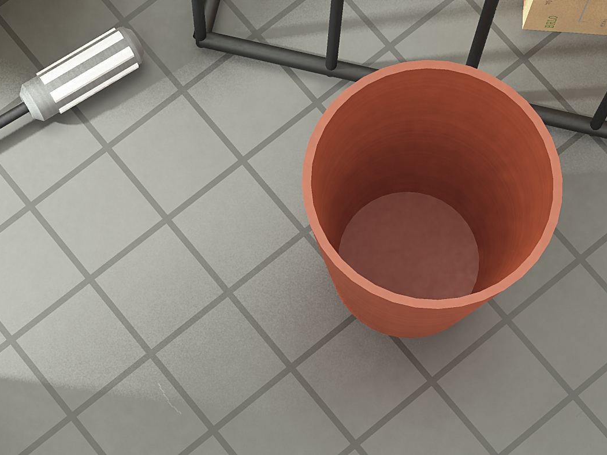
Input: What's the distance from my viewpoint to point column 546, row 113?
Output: Depth: 68.7 cm.
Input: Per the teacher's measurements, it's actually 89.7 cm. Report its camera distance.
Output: 89.7 cm, as you mentioned.
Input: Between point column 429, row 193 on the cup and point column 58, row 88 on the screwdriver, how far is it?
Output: 19.6 cm
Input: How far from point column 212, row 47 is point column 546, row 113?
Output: Straight line: 17.6 cm.
